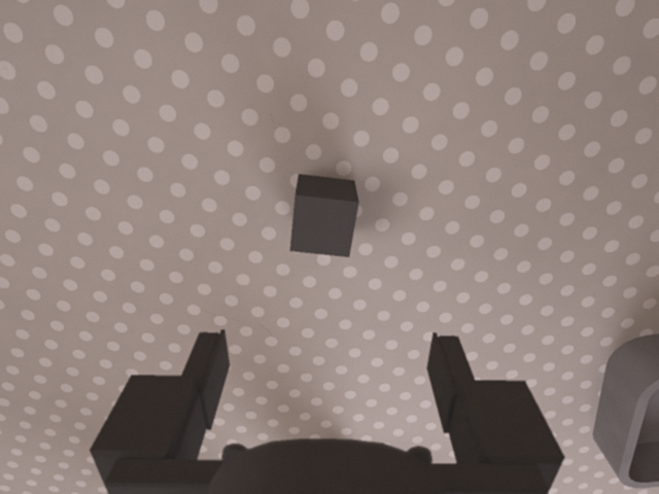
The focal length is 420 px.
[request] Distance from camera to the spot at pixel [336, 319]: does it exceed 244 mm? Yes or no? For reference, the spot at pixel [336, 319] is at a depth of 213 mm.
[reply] no
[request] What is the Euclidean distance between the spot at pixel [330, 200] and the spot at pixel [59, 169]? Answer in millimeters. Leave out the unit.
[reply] 115
